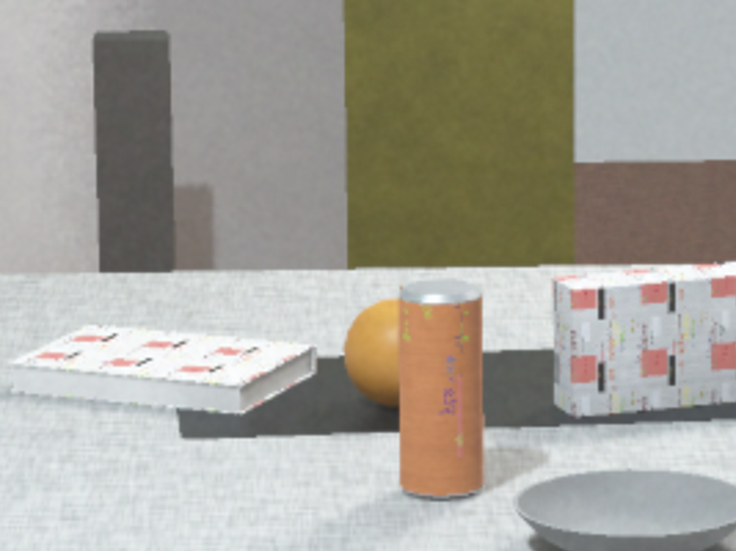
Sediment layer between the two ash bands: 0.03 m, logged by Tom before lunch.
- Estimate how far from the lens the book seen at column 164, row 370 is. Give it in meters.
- Approximately 2.89 m.
